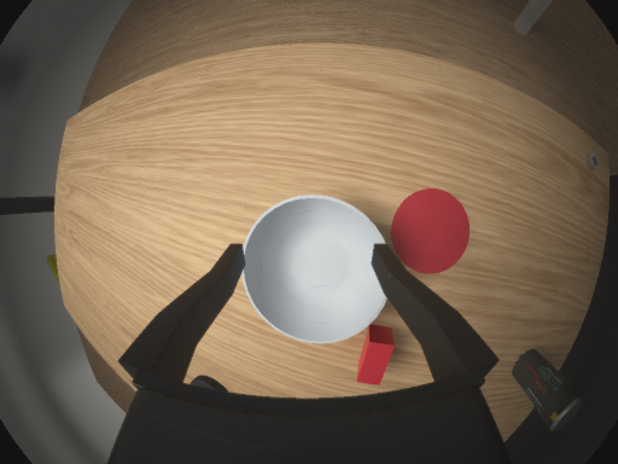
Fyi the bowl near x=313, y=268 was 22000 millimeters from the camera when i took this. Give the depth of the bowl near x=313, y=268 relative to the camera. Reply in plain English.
Roughly 246 millimeters. The 22000 millimeters figure must have the wrong number or unit.

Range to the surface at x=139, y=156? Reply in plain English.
Depth: 313 millimeters.

